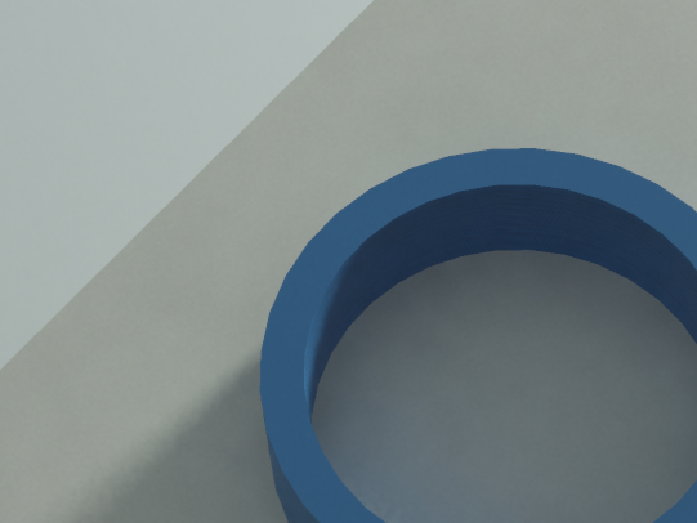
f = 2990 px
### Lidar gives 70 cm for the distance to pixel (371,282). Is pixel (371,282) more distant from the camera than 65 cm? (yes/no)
Yes.

